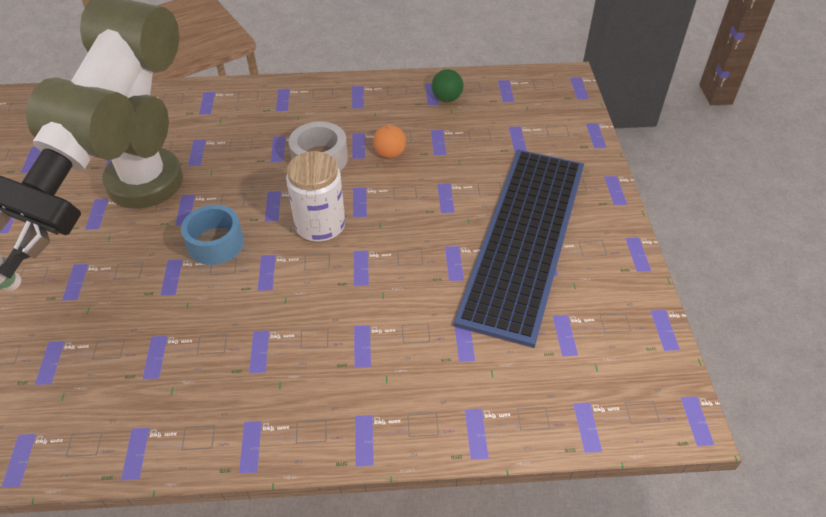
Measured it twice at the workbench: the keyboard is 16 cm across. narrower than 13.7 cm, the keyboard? no
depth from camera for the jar 146.8 cm
